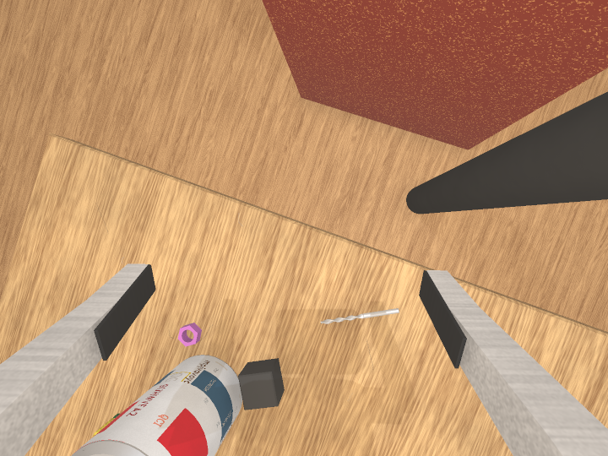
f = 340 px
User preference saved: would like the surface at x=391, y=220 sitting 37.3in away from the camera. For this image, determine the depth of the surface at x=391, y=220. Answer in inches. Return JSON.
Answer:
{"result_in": 44}
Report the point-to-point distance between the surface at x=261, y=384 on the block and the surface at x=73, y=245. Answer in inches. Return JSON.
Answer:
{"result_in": 8.2}
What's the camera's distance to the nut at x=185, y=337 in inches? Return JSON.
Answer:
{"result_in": 11.5}
